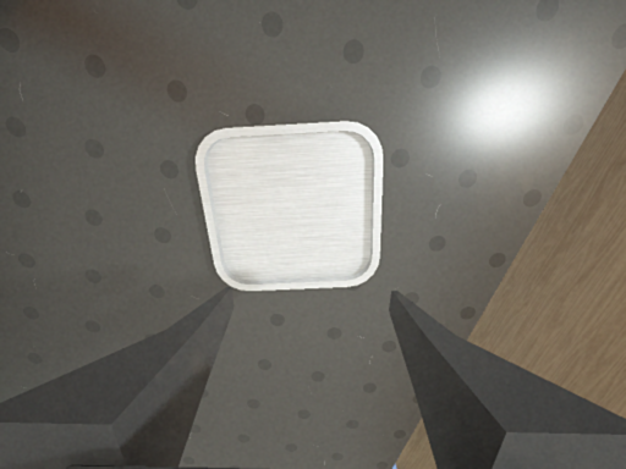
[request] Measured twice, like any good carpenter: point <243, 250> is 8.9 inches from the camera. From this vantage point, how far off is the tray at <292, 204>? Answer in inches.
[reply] 8.4
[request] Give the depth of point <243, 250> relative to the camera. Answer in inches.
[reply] 8.9
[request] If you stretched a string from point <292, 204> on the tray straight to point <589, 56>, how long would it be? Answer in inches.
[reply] 9.1
